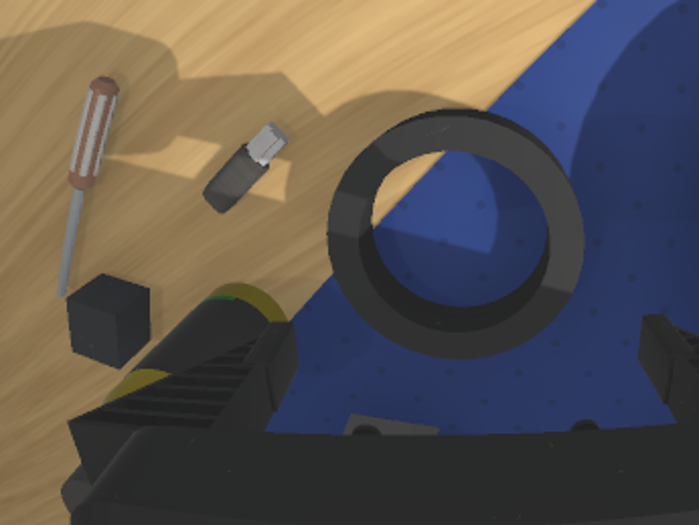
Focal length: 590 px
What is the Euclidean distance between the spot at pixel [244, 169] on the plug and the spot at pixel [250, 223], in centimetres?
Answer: Roughly 3 centimetres.
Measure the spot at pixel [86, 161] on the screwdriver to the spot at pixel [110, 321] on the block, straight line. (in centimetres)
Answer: ~8 centimetres
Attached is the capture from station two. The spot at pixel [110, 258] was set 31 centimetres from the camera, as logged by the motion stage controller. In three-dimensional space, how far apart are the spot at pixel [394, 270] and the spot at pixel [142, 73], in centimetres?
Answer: Straight line: 15 centimetres.
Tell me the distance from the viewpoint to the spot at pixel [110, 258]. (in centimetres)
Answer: The stated value is 31 centimetres.
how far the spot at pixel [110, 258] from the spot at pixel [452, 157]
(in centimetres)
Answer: I get 19 centimetres.
